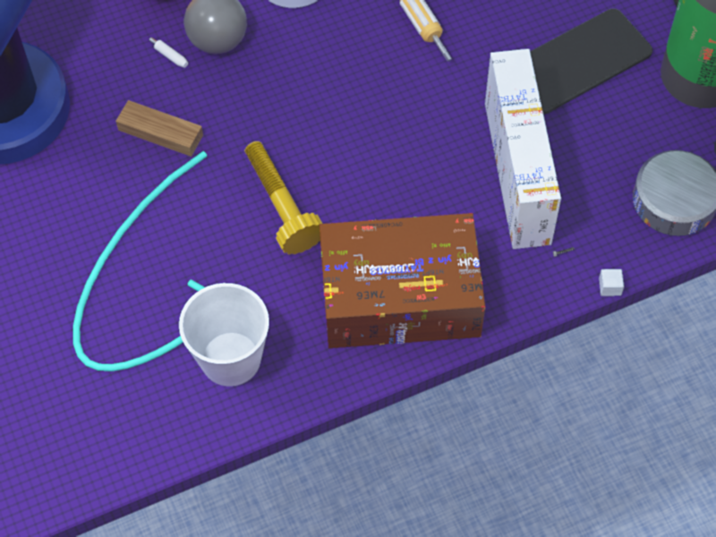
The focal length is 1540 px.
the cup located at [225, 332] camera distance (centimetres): 150
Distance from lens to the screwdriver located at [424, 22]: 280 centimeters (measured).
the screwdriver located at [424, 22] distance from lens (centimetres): 280
